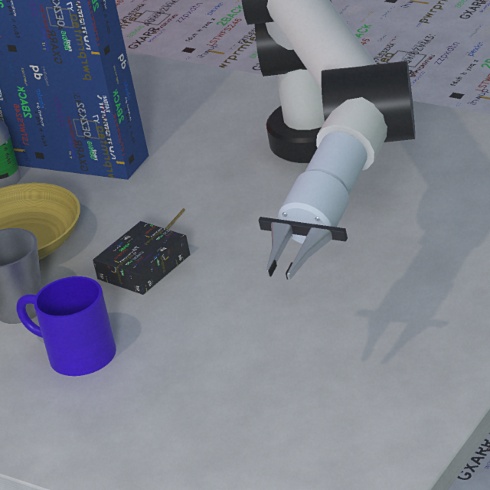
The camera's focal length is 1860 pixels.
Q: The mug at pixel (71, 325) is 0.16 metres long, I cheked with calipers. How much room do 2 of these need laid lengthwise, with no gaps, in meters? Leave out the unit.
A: 0.32
